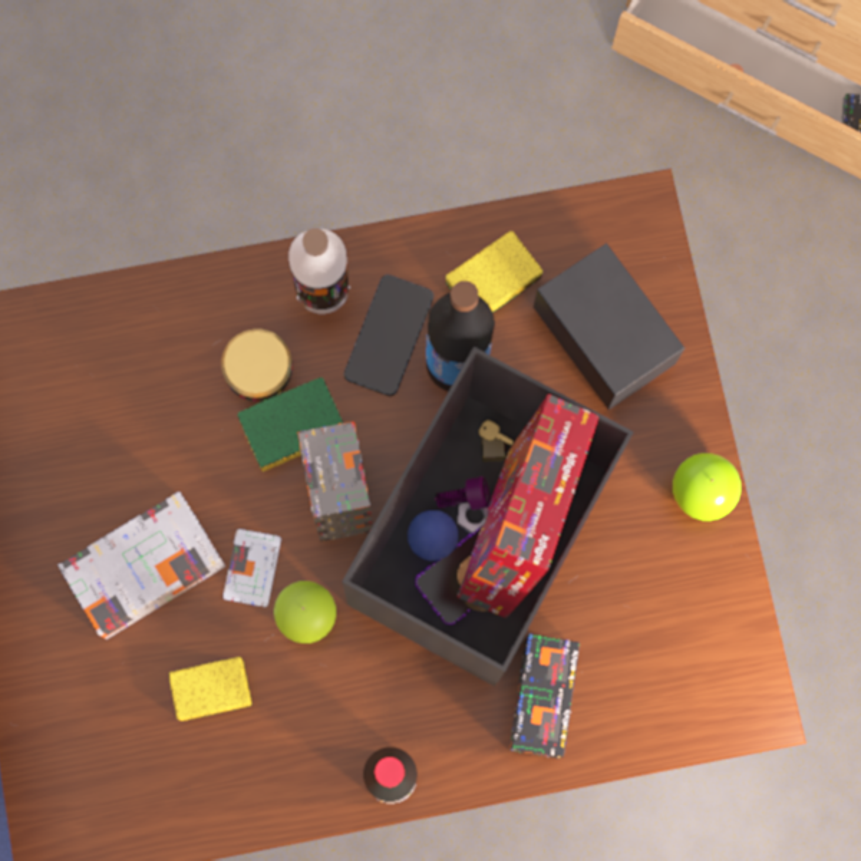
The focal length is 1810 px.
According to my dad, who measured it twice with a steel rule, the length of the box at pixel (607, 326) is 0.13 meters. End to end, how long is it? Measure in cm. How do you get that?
Actual span ≈ 13.0 cm (from the question)
There's nothing to calculate: the length is 13.0 cm.
